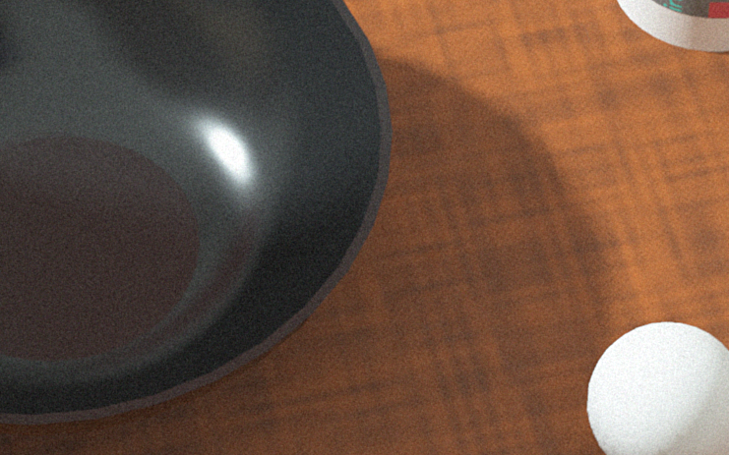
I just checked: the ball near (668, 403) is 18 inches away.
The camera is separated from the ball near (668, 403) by 18 inches.
